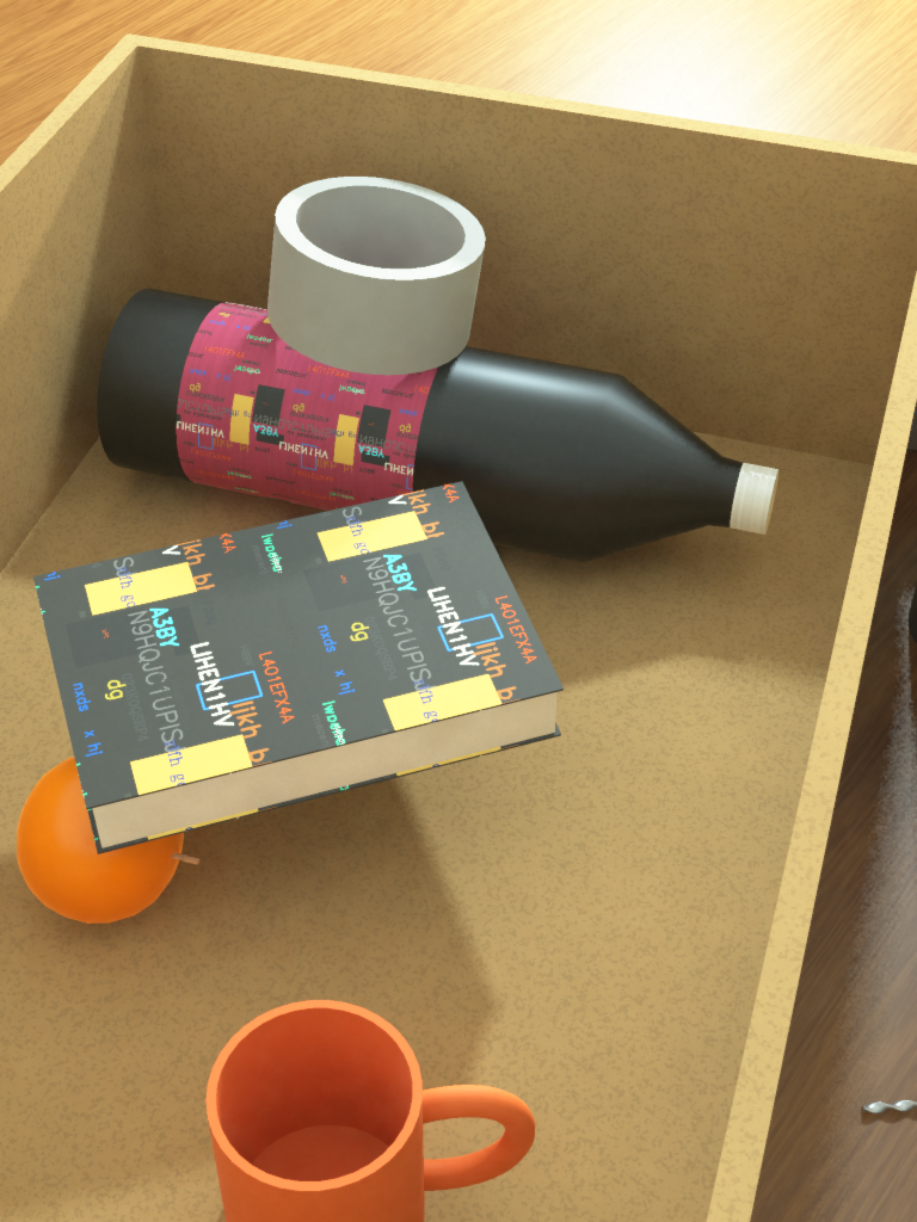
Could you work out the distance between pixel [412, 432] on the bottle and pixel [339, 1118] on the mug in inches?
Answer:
approx. 12.3 in
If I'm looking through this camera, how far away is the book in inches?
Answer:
approx. 26.3 in
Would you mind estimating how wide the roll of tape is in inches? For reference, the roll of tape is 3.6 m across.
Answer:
Roughly 3.6 in. The 3.6 m figure must have the wrong number or unit.
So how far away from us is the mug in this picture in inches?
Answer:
approx. 24.7 in
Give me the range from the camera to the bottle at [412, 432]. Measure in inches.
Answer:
approx. 31.6 in
